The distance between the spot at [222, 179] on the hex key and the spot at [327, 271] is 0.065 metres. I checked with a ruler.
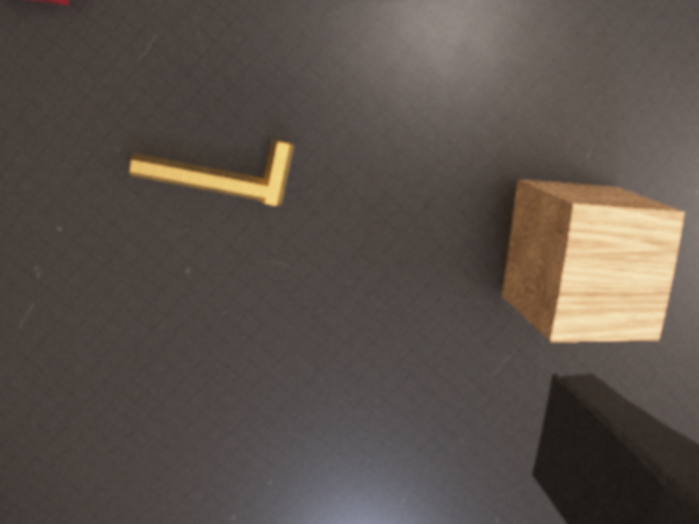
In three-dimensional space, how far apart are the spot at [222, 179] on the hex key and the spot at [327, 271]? 0.065 metres
